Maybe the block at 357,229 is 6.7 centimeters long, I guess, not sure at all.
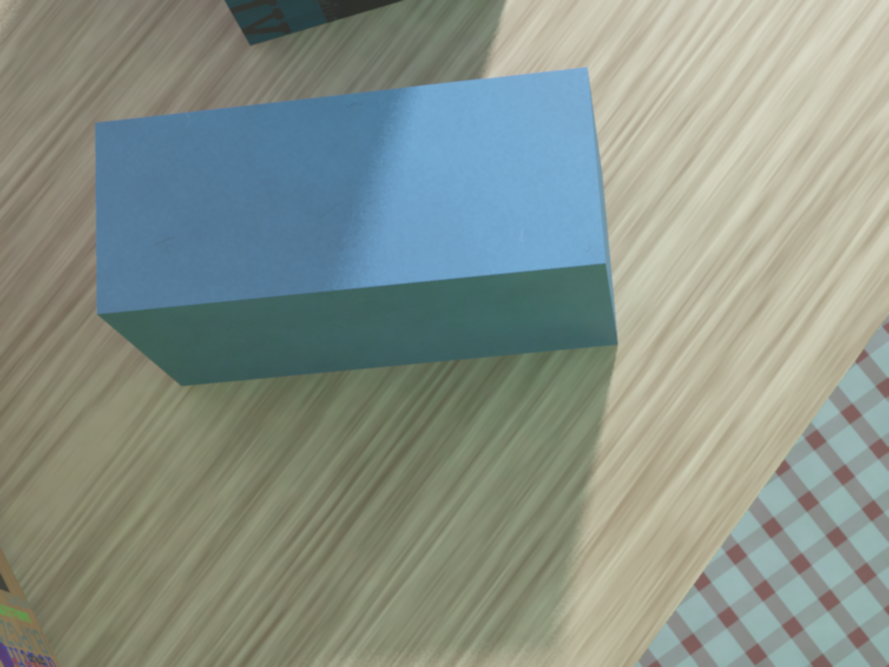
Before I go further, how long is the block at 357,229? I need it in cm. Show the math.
Depth ≈ 31.9 cm
Edge pixels: (97, 254), (604, 205)
Size in pixels = √((604 - 97)² + (254 - 205)²) = 509 px
Focal length ≈ 1770 px
Physical size = depth × size in pixels / focal length = 31.9 × 509 / 1770 = 9.2 cm
